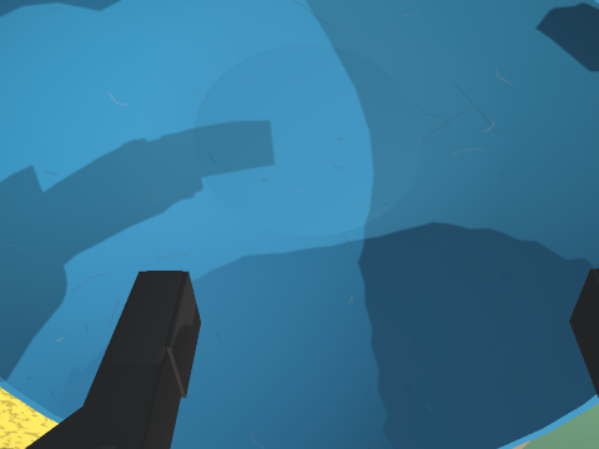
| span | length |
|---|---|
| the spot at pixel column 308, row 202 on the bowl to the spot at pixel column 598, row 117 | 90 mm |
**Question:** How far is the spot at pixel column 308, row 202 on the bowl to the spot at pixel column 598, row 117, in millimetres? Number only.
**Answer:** 90

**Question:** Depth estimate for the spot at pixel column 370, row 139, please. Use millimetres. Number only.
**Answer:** 176

